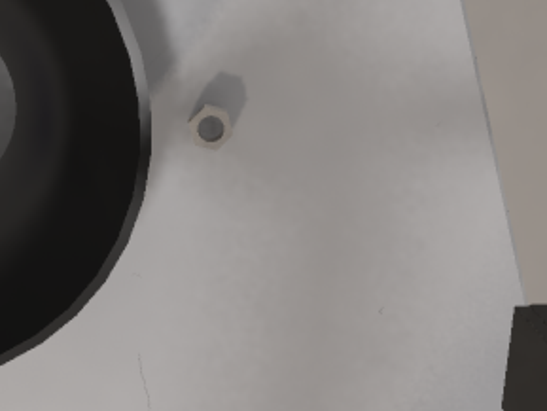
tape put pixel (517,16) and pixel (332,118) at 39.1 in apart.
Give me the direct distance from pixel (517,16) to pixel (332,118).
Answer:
39.1 in
